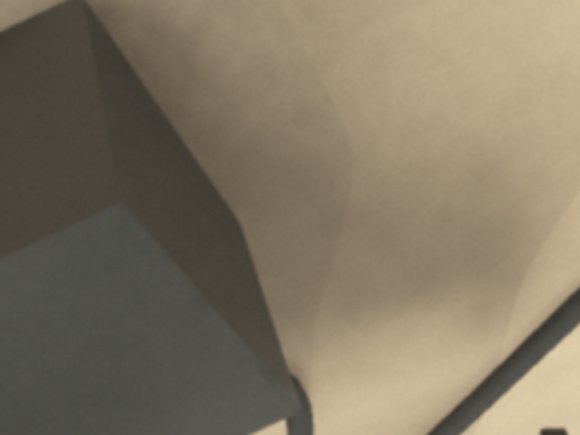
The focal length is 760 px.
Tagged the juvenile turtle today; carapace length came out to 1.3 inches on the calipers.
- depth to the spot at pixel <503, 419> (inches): 8.5
